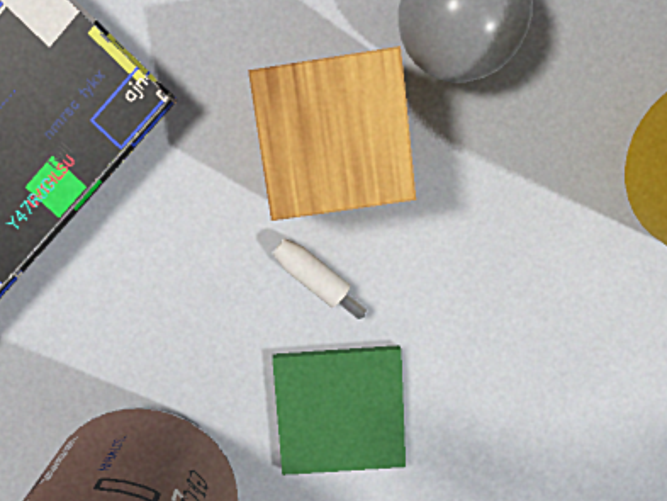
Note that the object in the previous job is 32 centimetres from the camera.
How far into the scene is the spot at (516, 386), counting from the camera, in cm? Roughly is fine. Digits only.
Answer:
27
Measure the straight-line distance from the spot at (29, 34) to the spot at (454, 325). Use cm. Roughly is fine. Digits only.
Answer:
17
